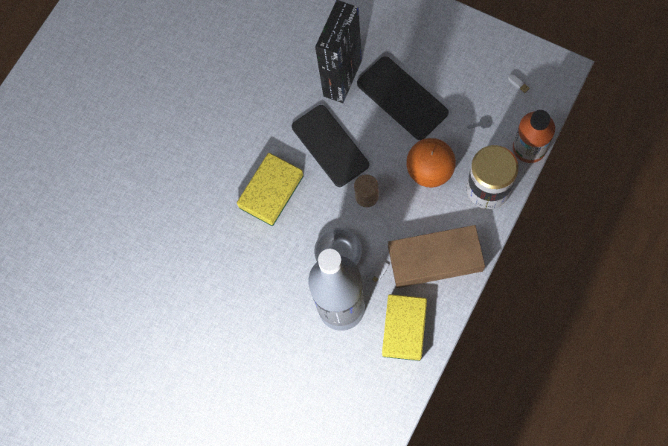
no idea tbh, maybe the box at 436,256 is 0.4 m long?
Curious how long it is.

0.15 m

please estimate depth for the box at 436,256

1.46 m

